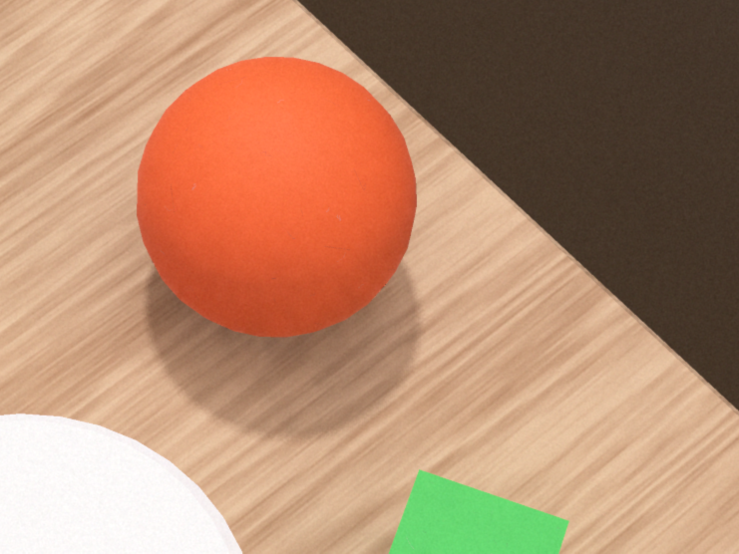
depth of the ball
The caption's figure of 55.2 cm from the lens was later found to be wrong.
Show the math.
Physical size ≈ 5.5 cm
Endpoints: (137, 197), (416, 197)
Size in the image = 416 − 137 = 279 px
Focal length ≈ 2520 px
Distance = focal length × physical size / size in the image = 2520 × 5.5 / 279 = 49.7 cm
